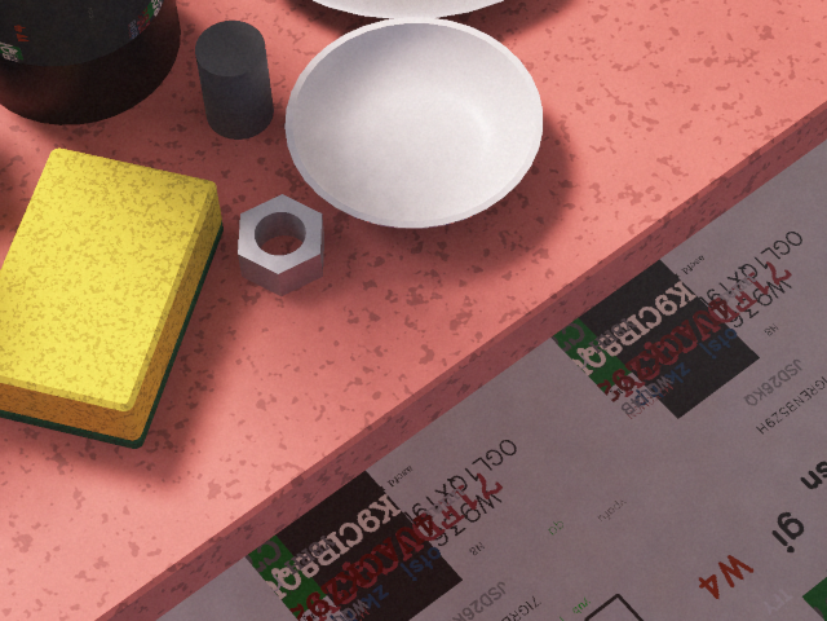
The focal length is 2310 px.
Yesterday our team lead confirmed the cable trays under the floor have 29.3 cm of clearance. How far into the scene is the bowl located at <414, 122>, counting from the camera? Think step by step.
Actual size ≈ 10.2 cm
Endpoints: (286, 122), (542, 122)
Size in pixels = 542 − 286 = 256 px
Distance = focal length × actual size ÷ size in pixels = 2310 × 10.2 ÷ 256 = 92.0 cm
